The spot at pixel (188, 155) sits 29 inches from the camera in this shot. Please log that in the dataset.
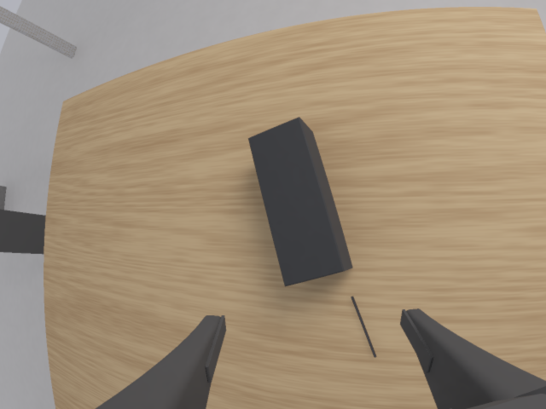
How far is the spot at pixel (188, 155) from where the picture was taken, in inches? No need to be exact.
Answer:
29 inches, as you mentioned.
